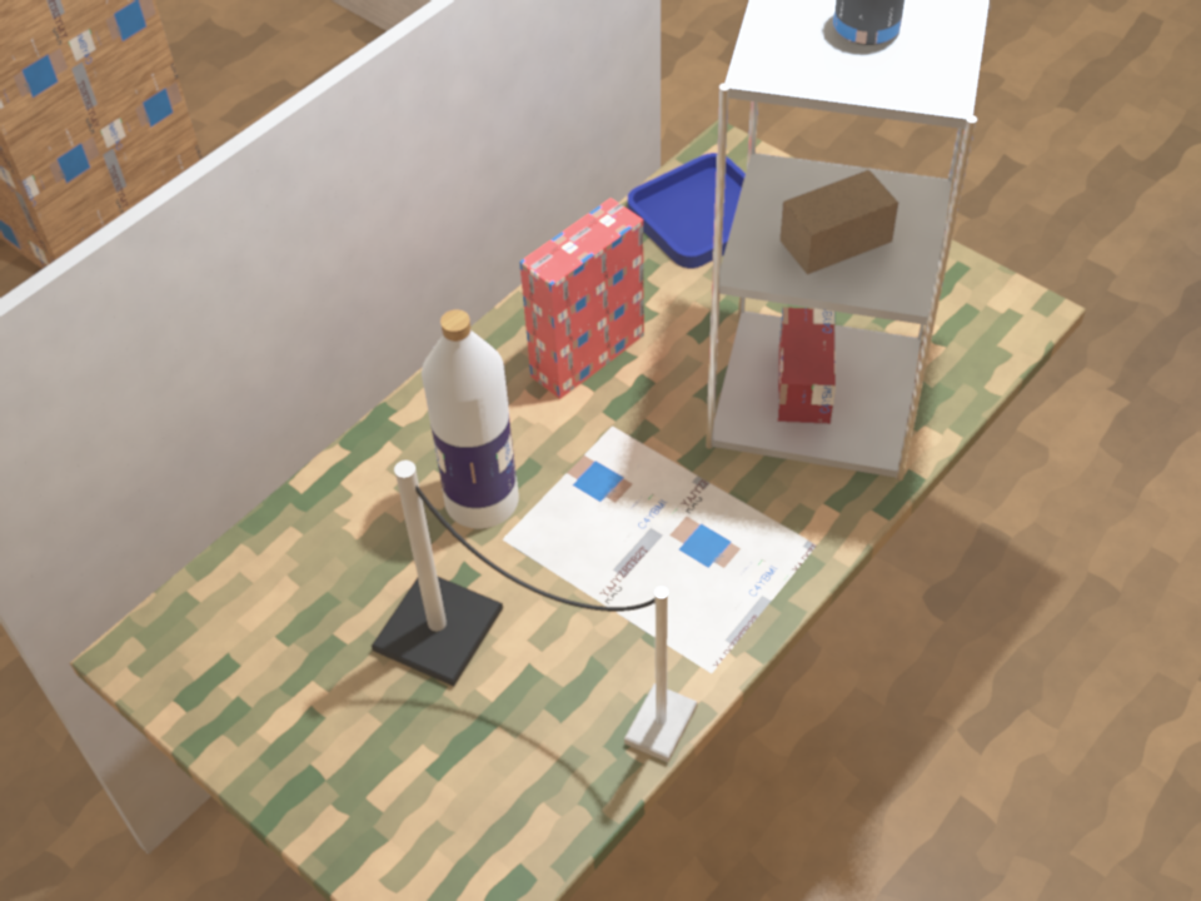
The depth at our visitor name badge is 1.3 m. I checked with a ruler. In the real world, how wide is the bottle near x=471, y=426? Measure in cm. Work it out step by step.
Distance ~ 171.1 cm
Edge pixels: (430, 424), (508, 414)
Size in pixels = sqrt((508 - 430)**2 + (424 - 414)**2) = 79 px
Focal length ~ 1570 px
True size = distance * size in pixels / focal length = 171.1 * 79 / 1570 = 8.6 cm
